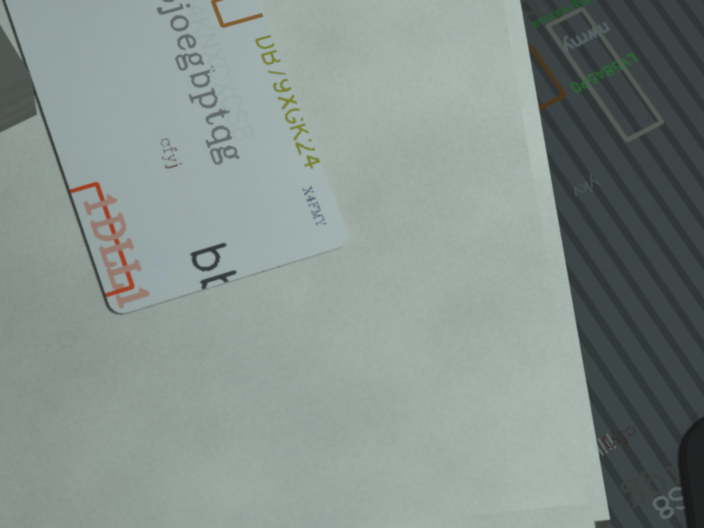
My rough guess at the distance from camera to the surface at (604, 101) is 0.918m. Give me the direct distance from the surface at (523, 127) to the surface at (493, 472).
0.081m

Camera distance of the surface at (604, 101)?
1.082m

